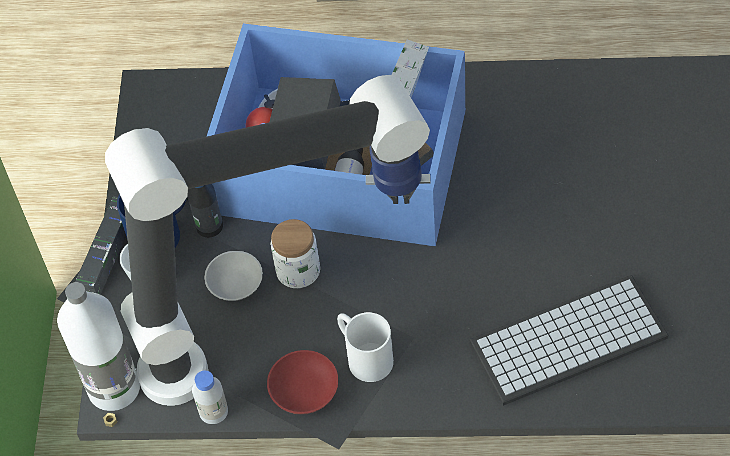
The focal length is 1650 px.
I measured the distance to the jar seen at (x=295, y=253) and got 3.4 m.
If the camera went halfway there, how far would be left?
1.7 m
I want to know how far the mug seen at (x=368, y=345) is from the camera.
3.42 m
